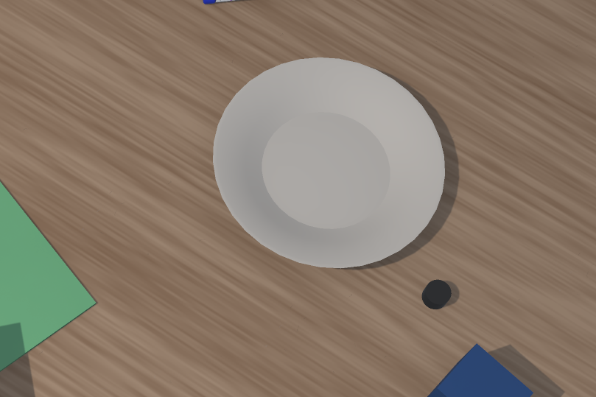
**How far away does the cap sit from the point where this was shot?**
approx. 741 mm

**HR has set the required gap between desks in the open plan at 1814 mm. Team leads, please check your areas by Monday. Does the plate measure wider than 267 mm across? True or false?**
false

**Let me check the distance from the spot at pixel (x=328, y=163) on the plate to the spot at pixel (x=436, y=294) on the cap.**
approx. 129 mm

